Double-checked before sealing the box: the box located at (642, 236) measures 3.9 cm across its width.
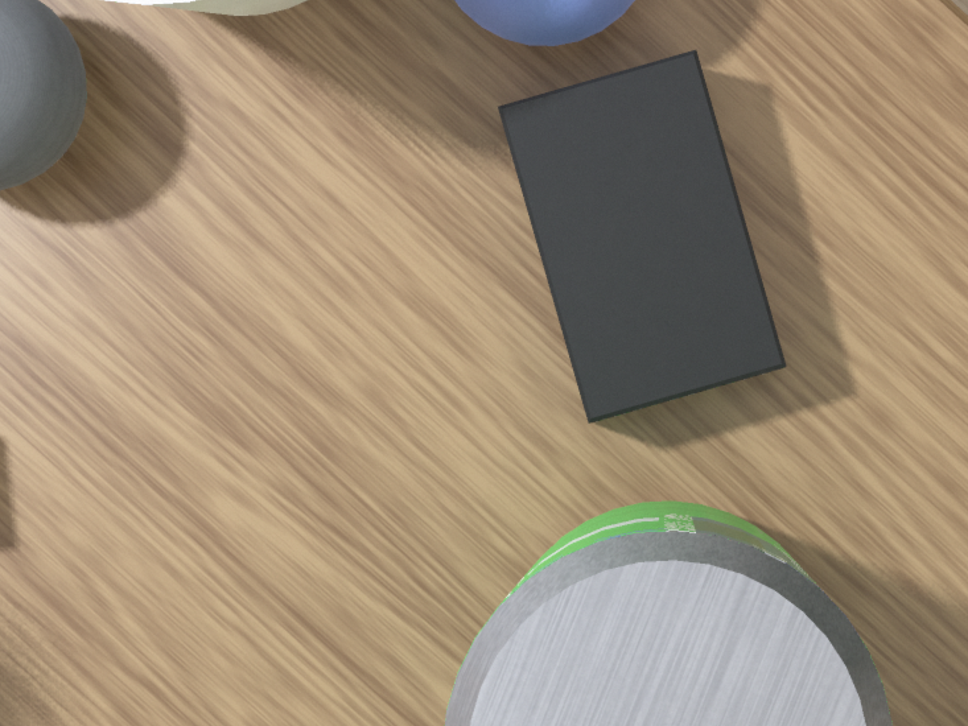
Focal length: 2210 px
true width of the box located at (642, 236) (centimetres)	3.9
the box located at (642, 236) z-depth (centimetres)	41.8
